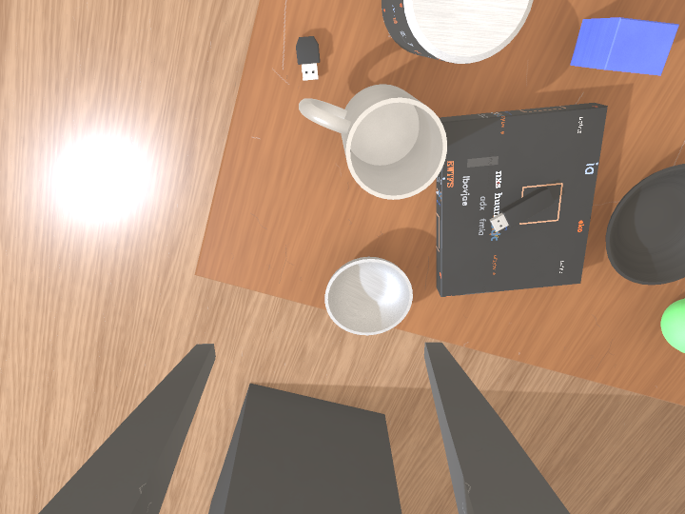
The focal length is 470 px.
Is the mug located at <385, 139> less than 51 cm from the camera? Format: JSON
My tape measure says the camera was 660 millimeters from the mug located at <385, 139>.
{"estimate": false}
